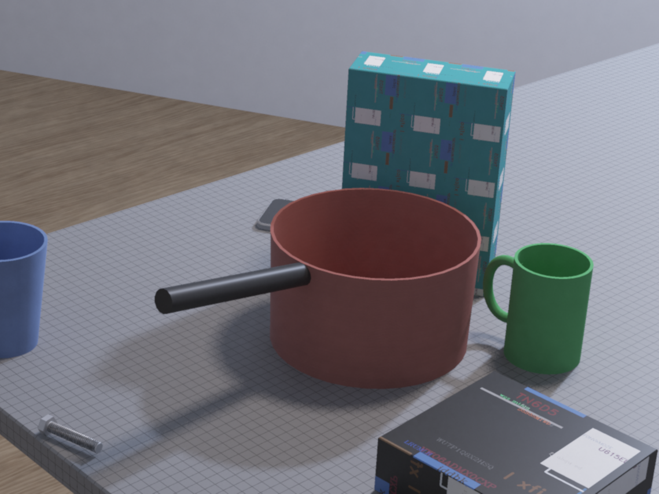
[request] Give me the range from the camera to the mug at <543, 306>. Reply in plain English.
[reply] Approximately 1.41 meters.
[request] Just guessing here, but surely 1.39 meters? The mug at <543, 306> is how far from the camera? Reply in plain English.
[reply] It's 1.41 meters away.
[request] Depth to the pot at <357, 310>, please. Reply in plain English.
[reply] 1.36 meters from the camera.
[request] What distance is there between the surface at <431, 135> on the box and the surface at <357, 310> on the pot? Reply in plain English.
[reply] I get 0.24 meters.
